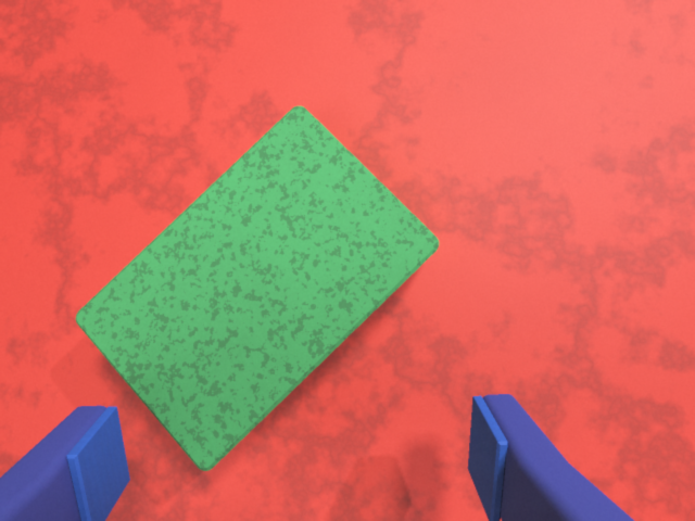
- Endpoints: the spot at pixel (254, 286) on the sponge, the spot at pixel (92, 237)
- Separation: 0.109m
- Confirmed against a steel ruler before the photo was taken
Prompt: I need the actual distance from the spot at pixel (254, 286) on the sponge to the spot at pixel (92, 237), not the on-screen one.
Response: 0.109m.

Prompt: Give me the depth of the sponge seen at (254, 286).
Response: ~0.163m.

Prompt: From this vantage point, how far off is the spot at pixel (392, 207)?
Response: ~0.163m.

